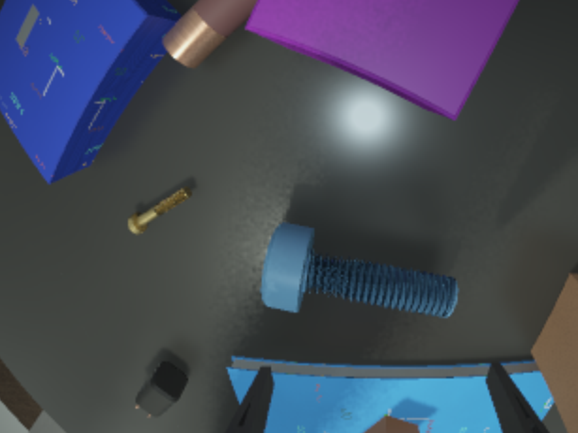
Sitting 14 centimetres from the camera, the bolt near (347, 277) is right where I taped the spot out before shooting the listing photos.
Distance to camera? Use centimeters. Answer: 14 centimetres.
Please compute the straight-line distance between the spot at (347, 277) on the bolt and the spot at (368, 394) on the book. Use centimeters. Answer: ~9.9 centimetres.
